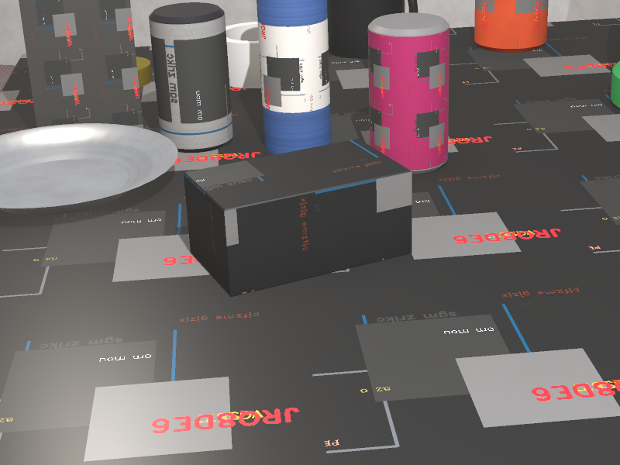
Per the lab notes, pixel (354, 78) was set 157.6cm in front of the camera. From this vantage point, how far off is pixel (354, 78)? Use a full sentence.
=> Relative to the camera, pixel (354, 78) sits at a depth of 157.6cm.
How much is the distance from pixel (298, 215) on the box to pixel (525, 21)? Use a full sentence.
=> The segment joining pixel (298, 215) on the box and pixel (525, 21) has a length of 80.3cm.
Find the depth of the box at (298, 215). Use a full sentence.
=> The range from the camera to the box at (298, 215) is 97.2cm.
